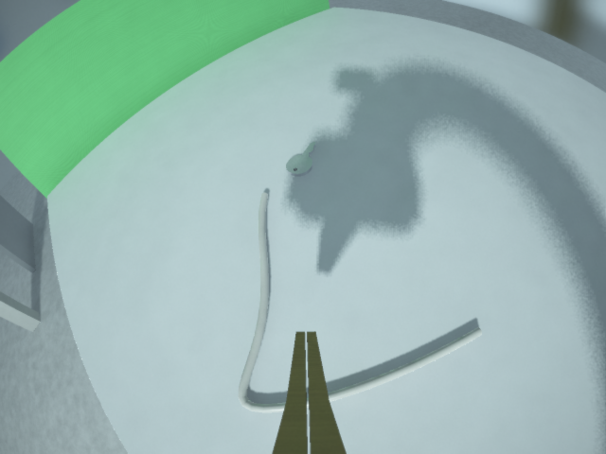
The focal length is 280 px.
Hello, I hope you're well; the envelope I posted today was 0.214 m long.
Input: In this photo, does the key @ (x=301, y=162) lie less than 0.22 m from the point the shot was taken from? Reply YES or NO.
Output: NO.
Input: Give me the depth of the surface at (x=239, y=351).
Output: 0.179 m.
